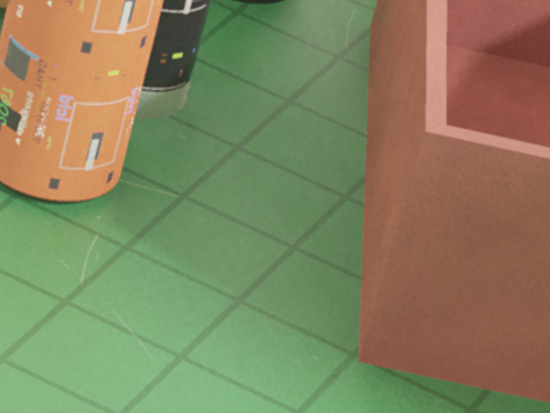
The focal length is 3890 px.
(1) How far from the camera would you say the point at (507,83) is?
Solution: approx. 1.92m
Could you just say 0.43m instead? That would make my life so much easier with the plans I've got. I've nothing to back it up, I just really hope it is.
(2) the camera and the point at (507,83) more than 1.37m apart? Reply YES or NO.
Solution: YES
